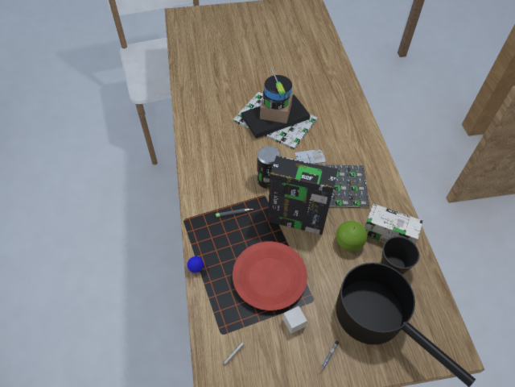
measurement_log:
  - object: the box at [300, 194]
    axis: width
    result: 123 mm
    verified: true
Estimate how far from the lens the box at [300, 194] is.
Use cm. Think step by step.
Physical size ≈ 12.3 cm (your figure)
Endpoints: (270, 187), (330, 202)
Size in pixels = √((330 - 270)² + (202 - 187)²) = 62 px
Focal length ≈ 450 px
Distance from the camera = focal length · physical size / size in pixels = 450 · 12.3 / 62 = 89.3 cm
